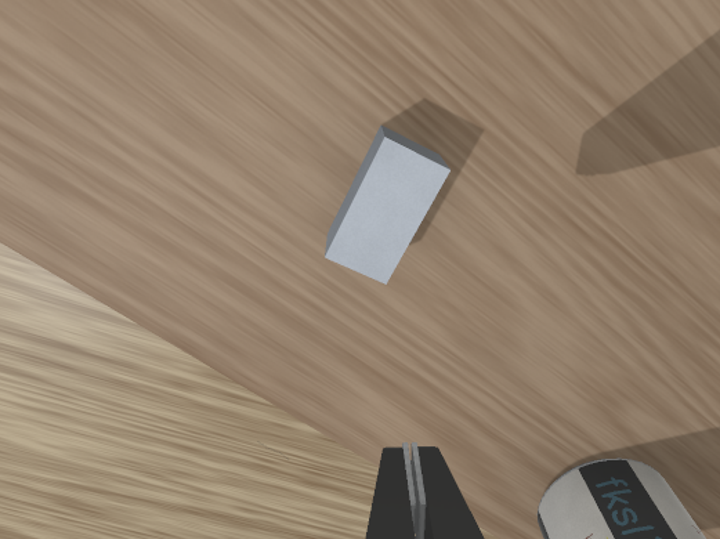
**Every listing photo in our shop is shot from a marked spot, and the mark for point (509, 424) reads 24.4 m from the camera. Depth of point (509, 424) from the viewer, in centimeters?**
It looks closer to 24.4 cm, so I'd double-check that 24.4 m.

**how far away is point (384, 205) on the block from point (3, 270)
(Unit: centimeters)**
I get 15.5 cm.

